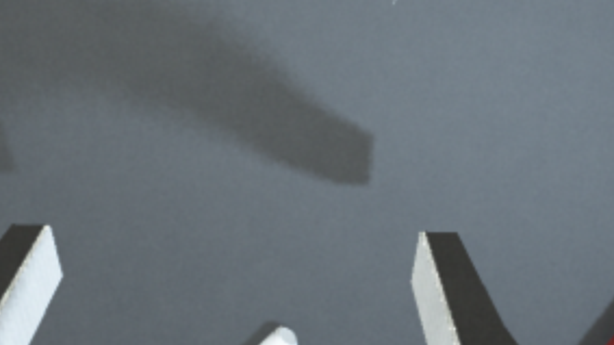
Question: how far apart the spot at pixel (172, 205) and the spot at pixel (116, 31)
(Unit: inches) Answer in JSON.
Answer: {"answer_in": 2}

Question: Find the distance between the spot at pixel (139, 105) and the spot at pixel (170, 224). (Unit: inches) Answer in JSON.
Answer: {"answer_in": 1.5}

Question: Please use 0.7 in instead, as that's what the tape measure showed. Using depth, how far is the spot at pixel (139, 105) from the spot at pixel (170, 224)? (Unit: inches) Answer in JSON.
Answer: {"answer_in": 0.7}

